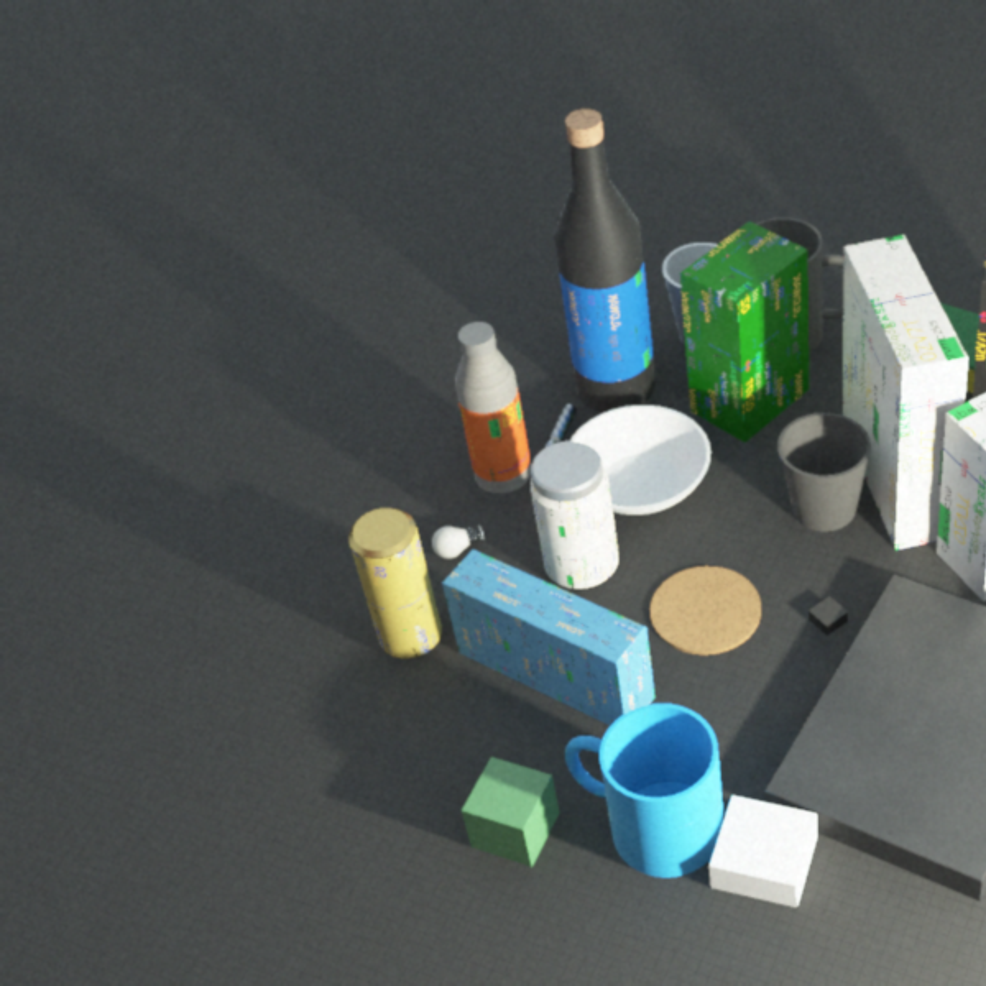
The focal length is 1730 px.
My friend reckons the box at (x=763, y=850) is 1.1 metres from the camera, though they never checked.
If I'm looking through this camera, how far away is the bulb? 1.5 metres
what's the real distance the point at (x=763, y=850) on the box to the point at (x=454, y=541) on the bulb 0.41 metres
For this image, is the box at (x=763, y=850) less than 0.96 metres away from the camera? no
